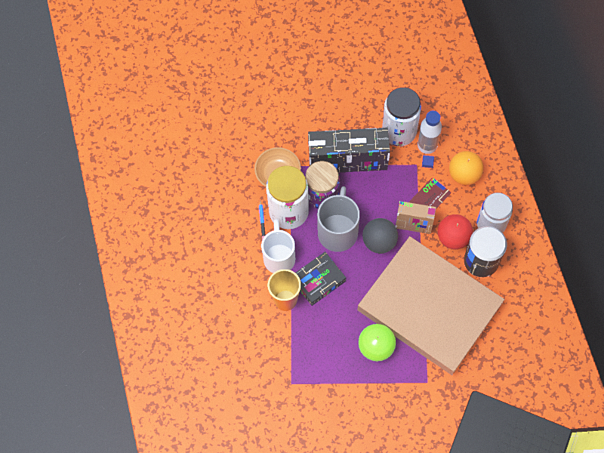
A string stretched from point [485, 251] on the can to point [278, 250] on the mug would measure 0.4 m.
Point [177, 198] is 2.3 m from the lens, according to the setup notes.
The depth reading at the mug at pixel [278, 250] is 2.2 m.
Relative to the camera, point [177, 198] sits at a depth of 2.3 m.
